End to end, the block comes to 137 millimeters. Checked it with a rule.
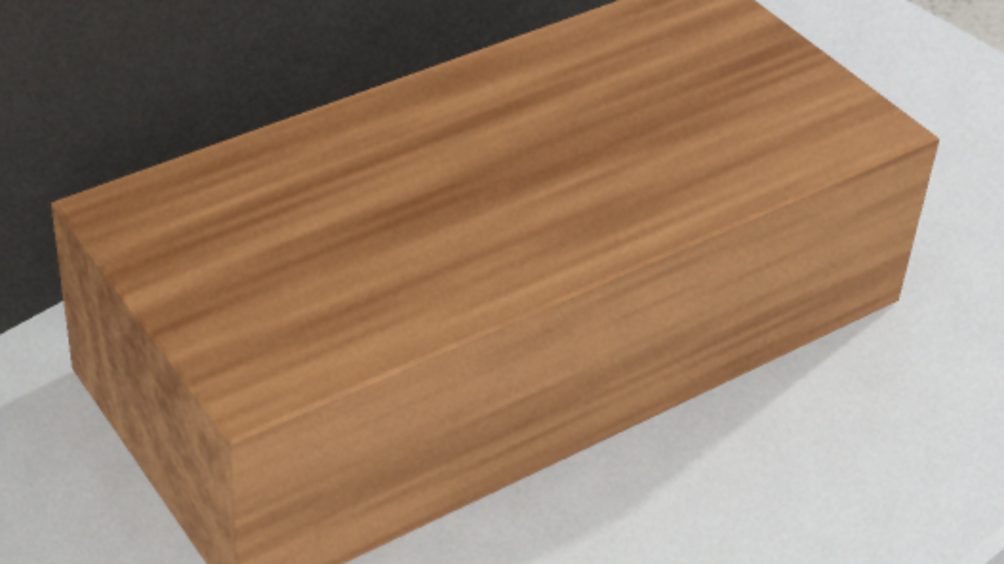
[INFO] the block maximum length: 137 millimeters.
